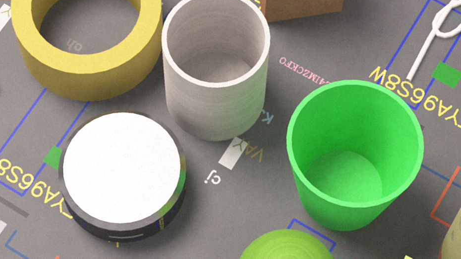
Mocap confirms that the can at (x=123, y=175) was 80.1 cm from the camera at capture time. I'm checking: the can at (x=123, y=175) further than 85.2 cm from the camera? No
